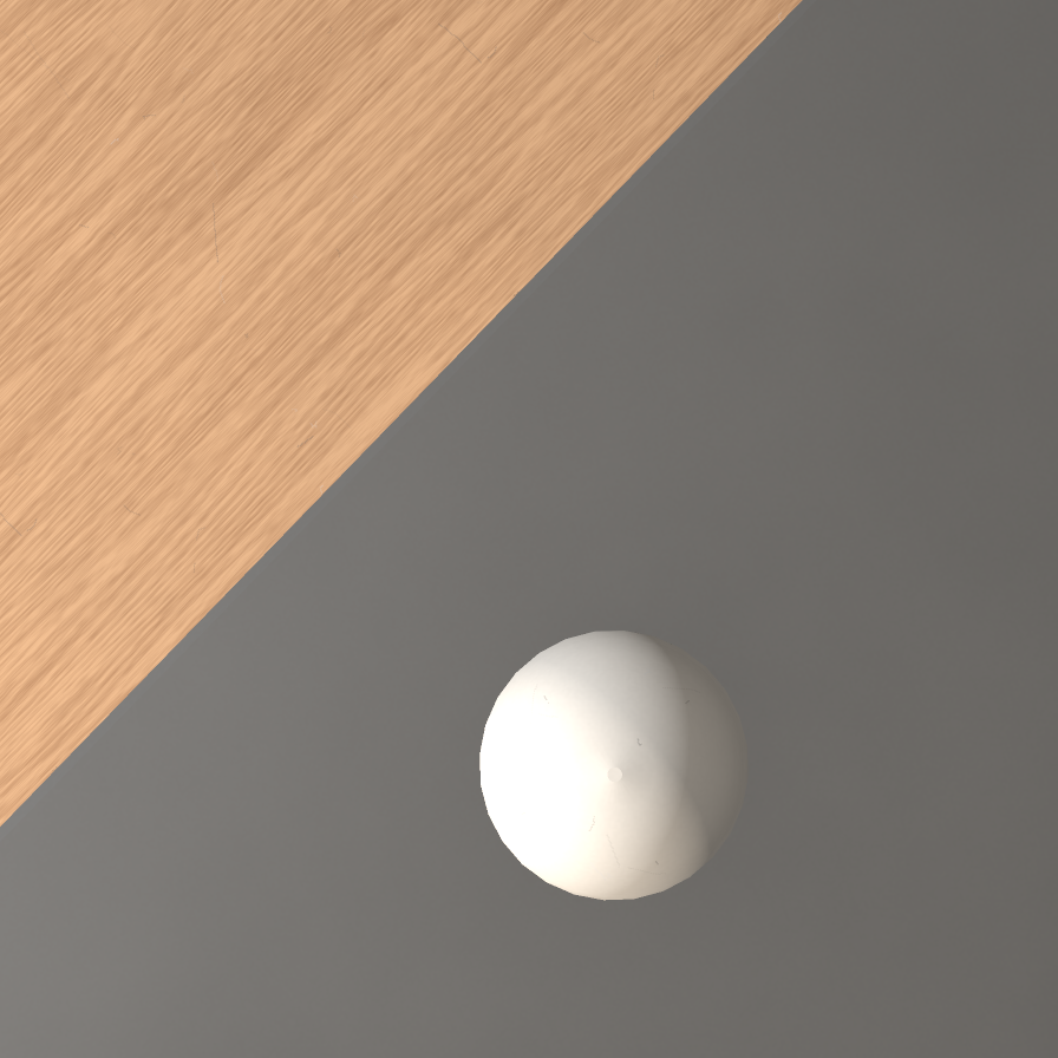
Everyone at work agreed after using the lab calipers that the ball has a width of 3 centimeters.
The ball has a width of 3 centimeters.
